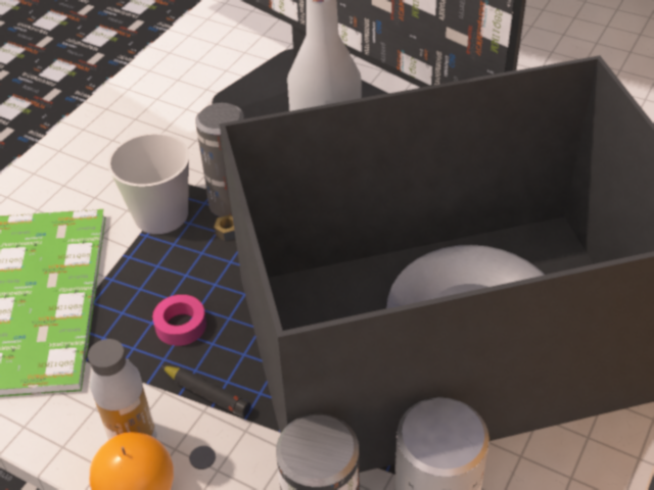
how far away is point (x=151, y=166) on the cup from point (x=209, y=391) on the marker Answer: Approximately 12.3 in
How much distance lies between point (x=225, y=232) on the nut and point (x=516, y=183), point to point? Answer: Approximately 12.9 in
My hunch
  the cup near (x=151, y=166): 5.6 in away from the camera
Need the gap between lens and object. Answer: Approximately 43.2 in
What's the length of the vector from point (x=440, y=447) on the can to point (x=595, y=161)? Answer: Approximately 15 in
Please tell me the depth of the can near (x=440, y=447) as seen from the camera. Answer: Approximately 29.6 in
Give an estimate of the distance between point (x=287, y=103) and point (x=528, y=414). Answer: Approximately 21.8 in
